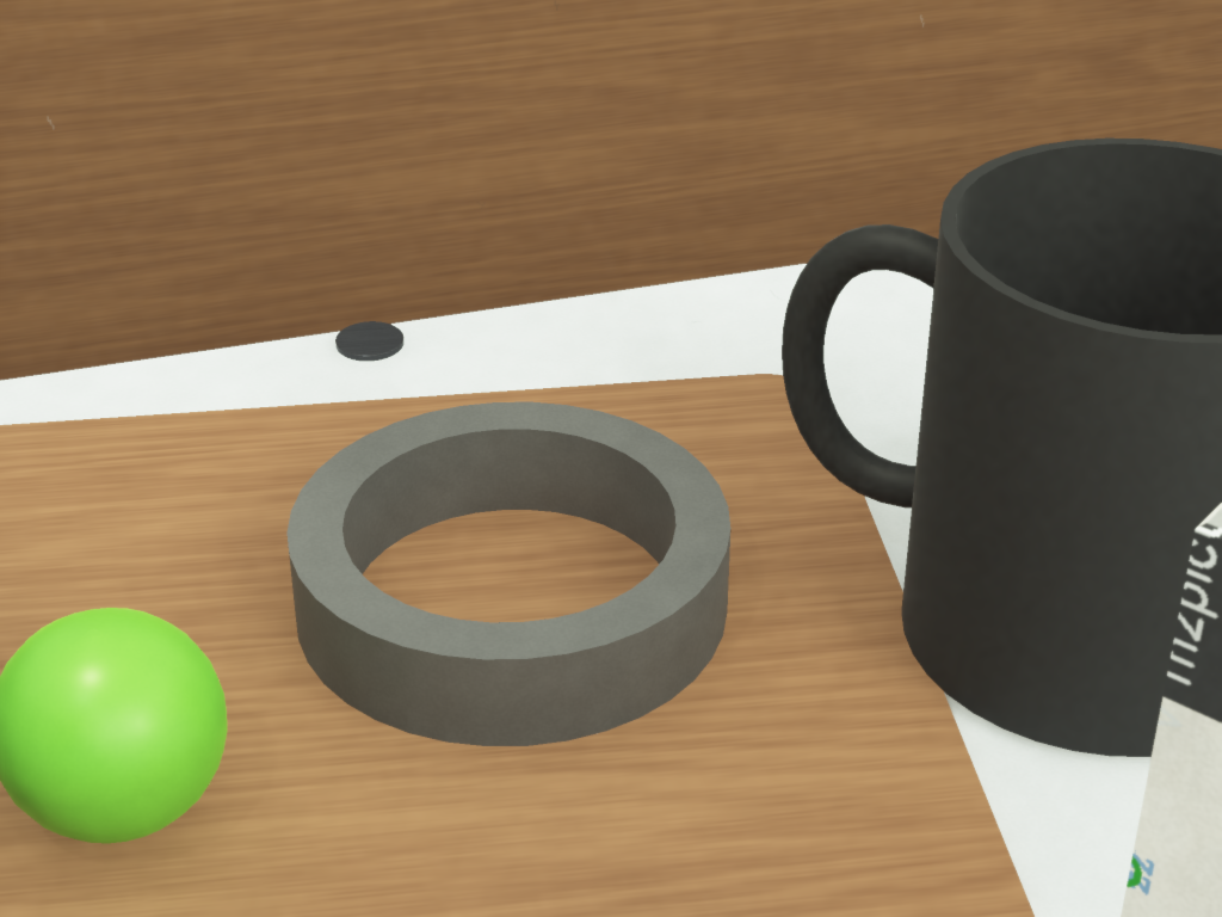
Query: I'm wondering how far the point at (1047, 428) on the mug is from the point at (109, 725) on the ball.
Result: approx. 19 cm
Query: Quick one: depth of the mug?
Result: approx. 41 cm
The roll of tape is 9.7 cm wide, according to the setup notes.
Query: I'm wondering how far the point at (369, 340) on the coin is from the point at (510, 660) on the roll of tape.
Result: approx. 18 cm
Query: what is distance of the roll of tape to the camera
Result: approx. 43.7 cm
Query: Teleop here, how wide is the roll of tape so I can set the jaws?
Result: 9.7 cm
